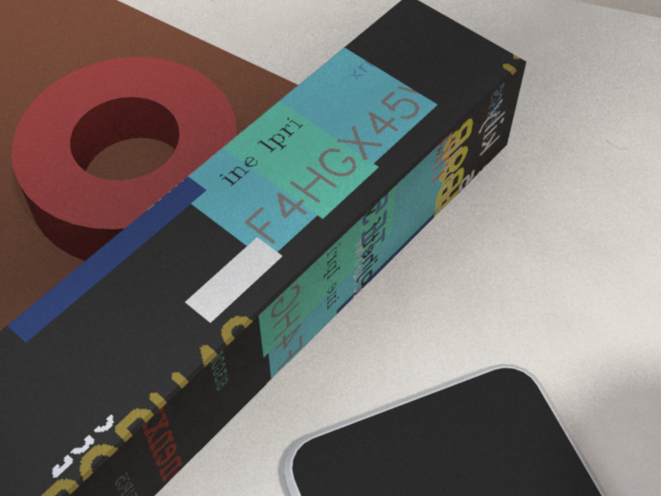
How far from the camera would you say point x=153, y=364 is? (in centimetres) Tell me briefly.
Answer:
It's 22 centimeters away.
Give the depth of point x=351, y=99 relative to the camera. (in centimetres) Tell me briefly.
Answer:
Roughly 26.5 centimeters from the viewpoint.
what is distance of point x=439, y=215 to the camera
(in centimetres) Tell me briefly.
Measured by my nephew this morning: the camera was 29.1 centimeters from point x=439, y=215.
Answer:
That's 29.1 centimeters.
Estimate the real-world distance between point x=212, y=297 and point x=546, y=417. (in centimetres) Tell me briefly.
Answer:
8.9 centimeters
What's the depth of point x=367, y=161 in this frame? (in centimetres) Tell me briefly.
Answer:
25.3 centimeters.
